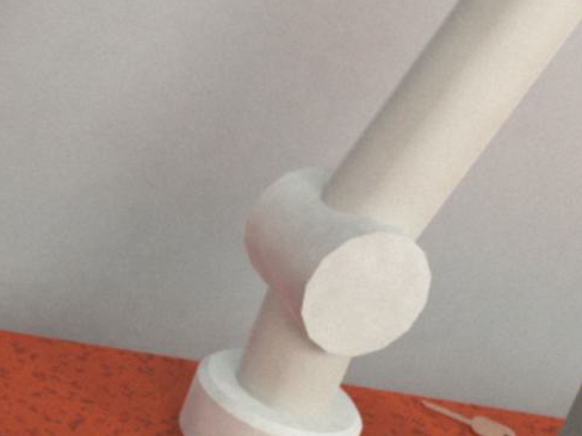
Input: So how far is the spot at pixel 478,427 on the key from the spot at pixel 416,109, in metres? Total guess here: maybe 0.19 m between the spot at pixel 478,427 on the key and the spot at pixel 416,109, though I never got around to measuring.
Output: 0.244 m
